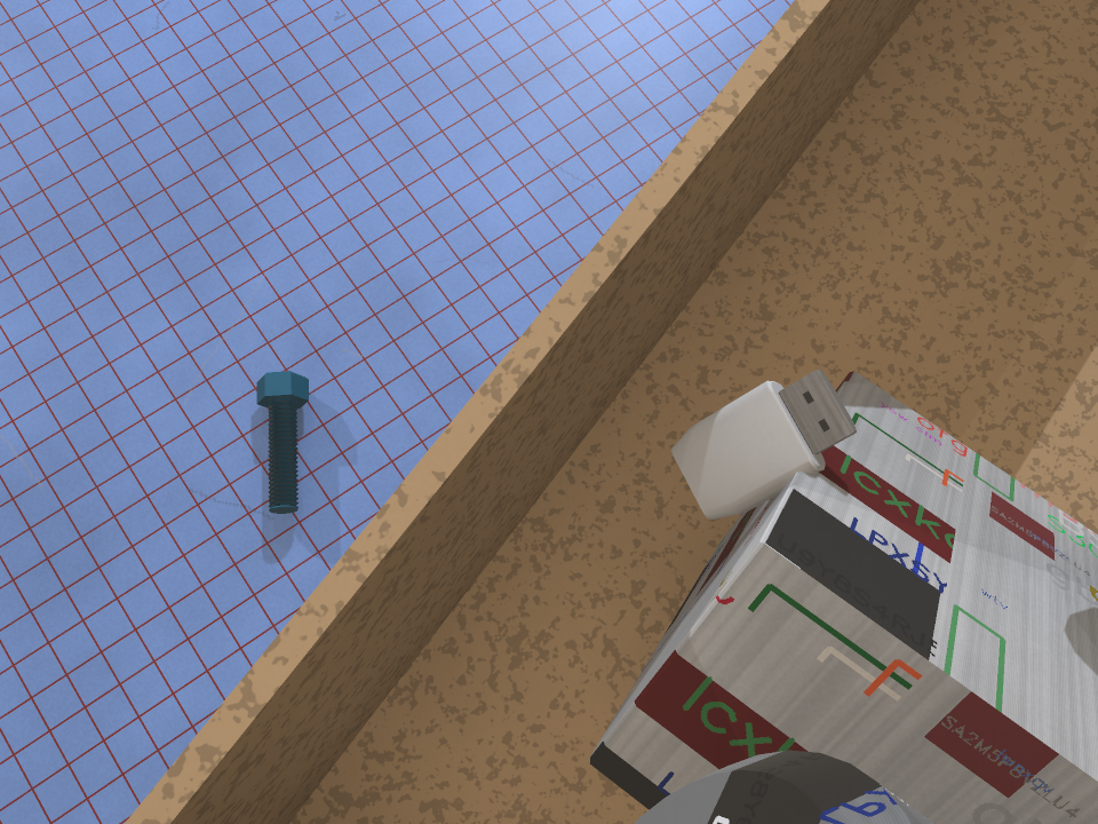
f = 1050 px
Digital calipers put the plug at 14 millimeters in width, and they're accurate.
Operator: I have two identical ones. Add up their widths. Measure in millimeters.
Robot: That would be 28 millimeters.
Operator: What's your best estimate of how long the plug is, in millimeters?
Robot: 25 millimeters.
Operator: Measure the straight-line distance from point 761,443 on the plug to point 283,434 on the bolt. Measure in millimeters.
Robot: Straight line: 103 millimeters.
